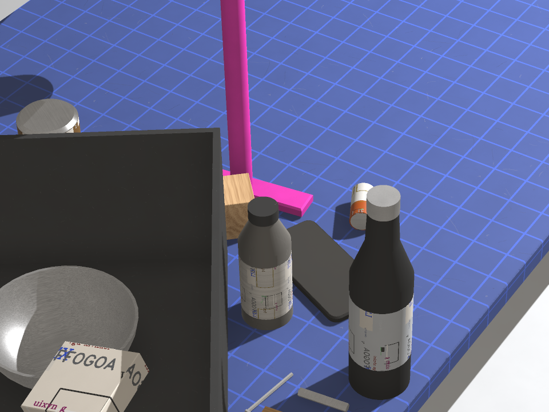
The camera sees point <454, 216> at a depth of 5.7 ft.
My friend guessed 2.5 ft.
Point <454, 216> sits 5.7 ft from the camera.
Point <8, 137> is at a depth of 5.2 ft.
